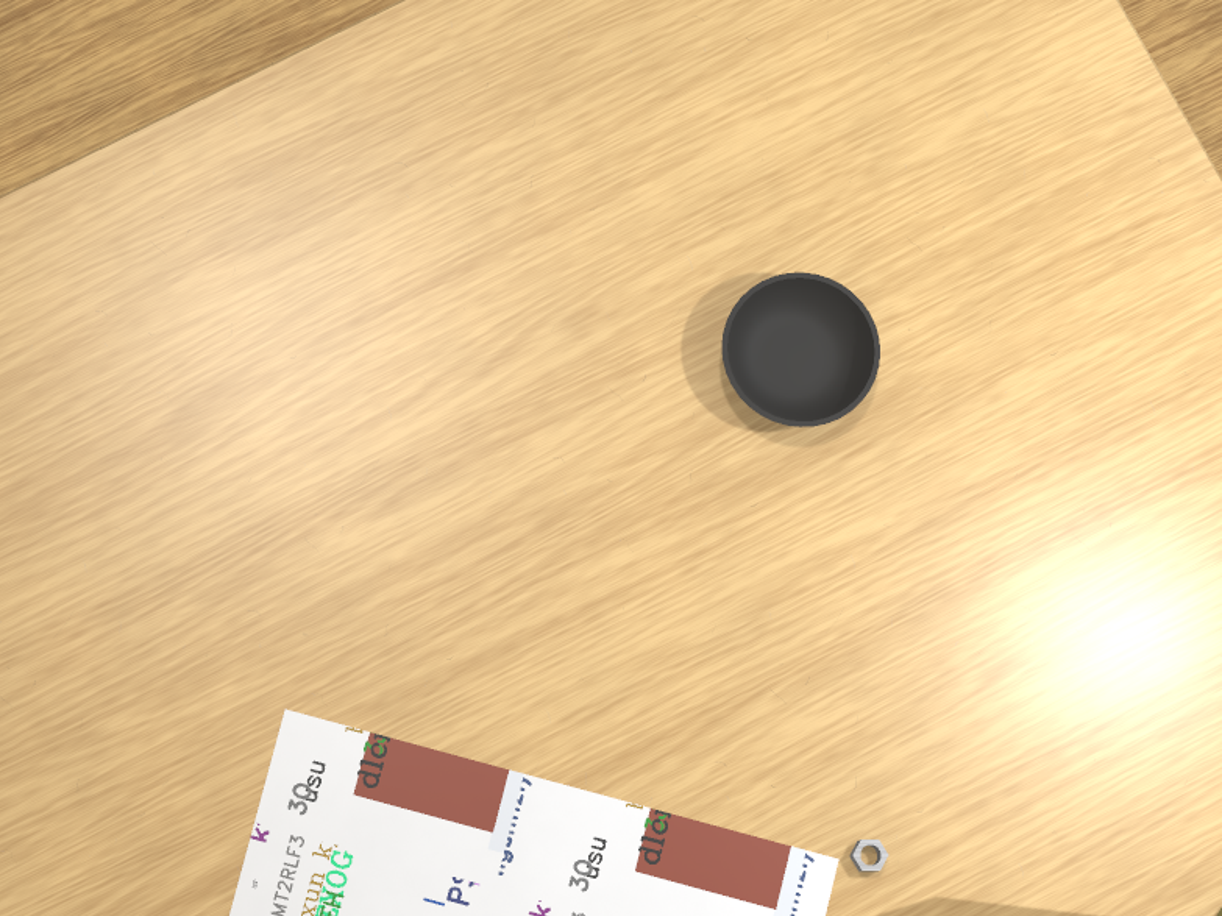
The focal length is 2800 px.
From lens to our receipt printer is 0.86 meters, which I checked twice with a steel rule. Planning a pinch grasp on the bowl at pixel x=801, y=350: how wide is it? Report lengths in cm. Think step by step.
Depth ≈ 147.4 cm
Opposite edges: (723, 350), (879, 350)
Apparent span = 879 - 723 = 156 px
Physical span = depth · apparent span / focal length = 147.4 · 156 / 2800 = 8.2 cm
